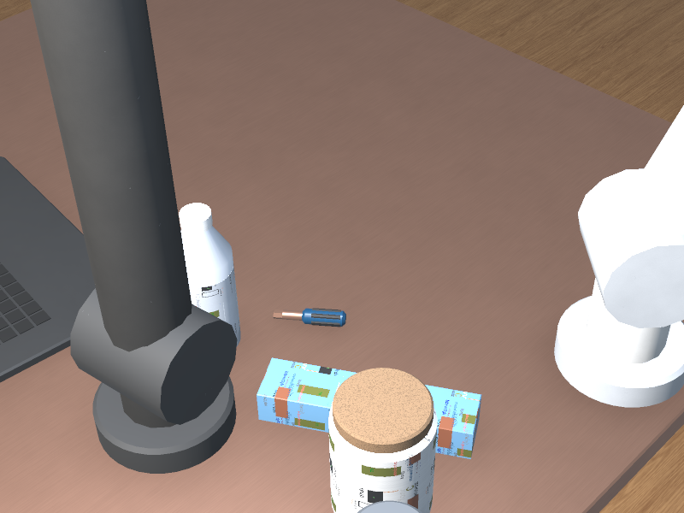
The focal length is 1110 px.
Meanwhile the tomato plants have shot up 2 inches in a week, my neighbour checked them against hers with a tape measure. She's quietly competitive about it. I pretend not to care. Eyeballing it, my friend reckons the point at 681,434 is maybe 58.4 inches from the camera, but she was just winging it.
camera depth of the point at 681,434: 73.8 inches.
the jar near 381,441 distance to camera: 34.2 inches.
